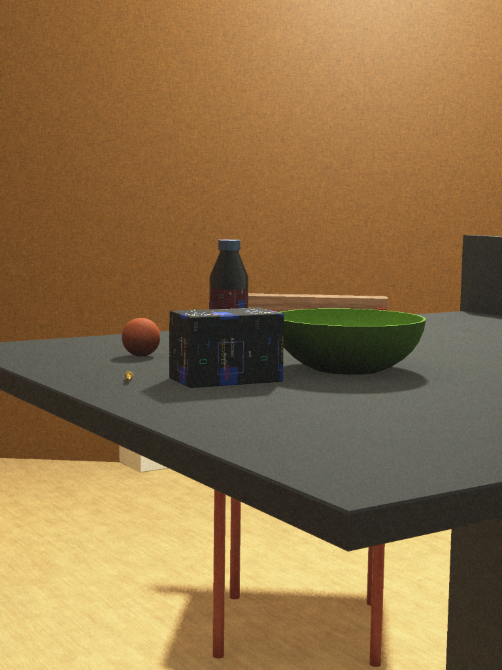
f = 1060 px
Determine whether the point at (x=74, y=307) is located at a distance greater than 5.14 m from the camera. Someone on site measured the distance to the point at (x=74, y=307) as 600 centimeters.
yes

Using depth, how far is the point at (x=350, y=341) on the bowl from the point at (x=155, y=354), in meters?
roughly 0.45 m

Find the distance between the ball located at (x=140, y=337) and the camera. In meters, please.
roughly 1.96 m

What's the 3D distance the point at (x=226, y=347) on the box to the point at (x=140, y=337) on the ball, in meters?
roughly 0.31 m

